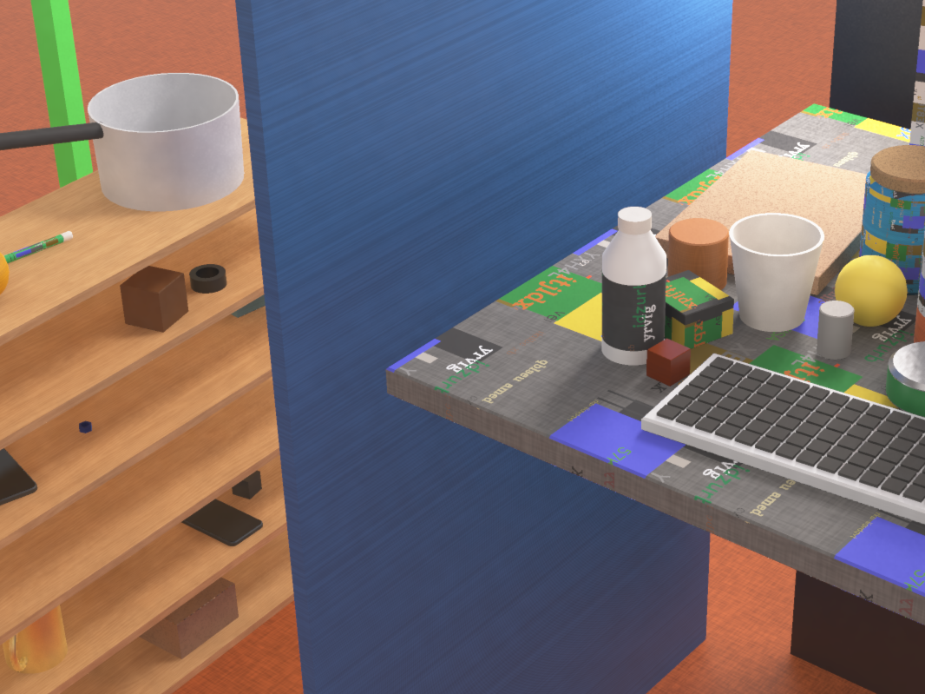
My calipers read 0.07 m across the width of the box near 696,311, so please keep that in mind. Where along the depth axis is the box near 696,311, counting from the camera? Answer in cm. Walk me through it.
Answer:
Real span = 7.0 cm (your figure)
Opposite edges: (666, 309), (732, 310)
Span in pixels = sqrt((732 - 666)^2 + (310 - 309)^2) = 66 px
Focal length: about 1890 px
Distance from the camera = focal length * real span / span in pixels = 1890 * 7.0 / 66 = 200.5 cm
